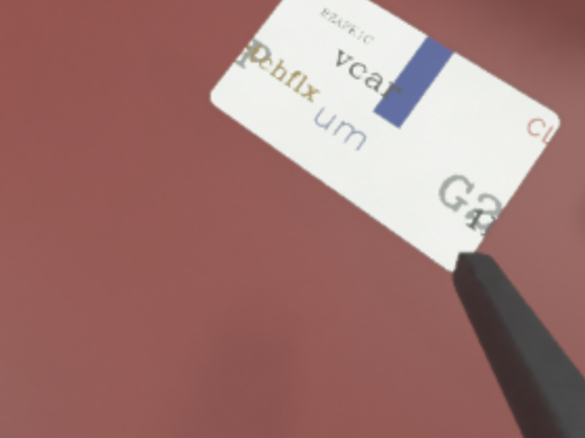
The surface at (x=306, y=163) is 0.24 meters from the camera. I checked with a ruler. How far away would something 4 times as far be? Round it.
0.96 meters.
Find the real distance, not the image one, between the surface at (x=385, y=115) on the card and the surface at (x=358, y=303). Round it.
0.07 meters.
